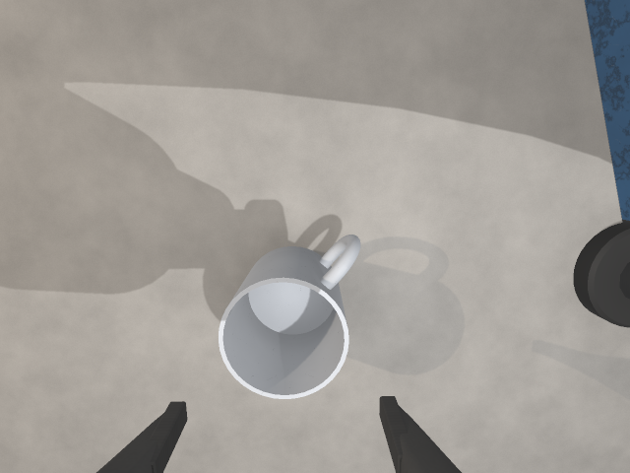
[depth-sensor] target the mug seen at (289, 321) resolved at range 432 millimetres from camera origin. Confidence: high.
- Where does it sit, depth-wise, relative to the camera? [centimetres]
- 43.2 centimeters
